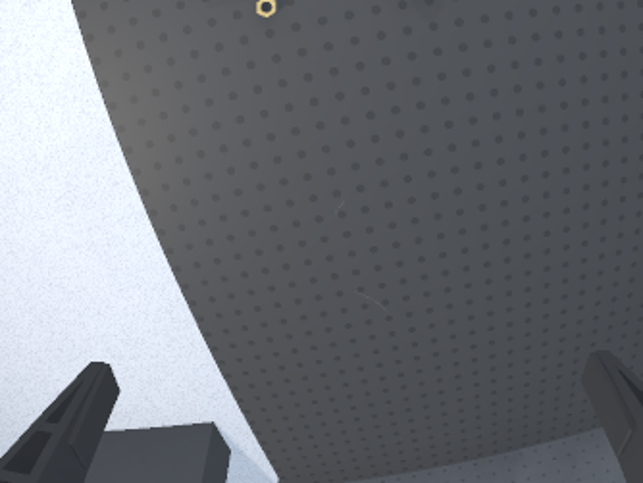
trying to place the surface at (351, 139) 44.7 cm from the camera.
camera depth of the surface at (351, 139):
37.9 cm
